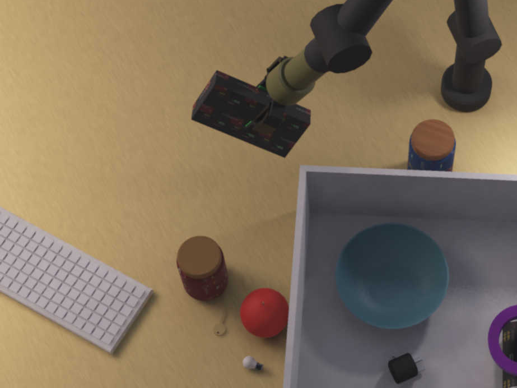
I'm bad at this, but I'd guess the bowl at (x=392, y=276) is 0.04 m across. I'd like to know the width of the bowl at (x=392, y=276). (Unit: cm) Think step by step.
Distance ~ 223.8 cm
Edge pixels: (335, 275), (448, 275)
Apparent span = 448 - 335 = 113 px
Focal length ~ 1320 px
Physical span = distance * apparent span / focal length = 223.8 * 113 / 1320 = 19.2 cm
